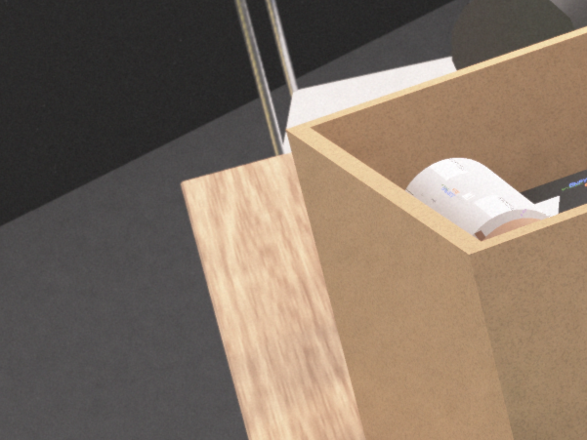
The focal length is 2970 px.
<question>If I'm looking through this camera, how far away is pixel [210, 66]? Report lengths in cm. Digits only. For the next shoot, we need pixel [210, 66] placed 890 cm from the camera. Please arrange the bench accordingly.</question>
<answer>523</answer>
